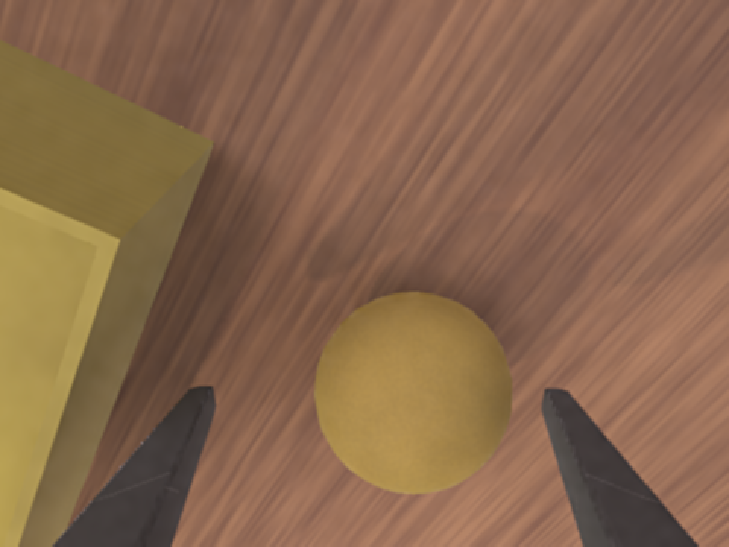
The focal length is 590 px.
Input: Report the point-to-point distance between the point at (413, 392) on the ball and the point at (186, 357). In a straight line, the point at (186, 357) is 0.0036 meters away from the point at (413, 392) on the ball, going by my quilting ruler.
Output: 0.0036 meters can't be right. It looks like about 0.067 meters.
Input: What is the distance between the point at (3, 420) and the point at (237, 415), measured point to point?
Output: Around 0.058 meters, point to point.
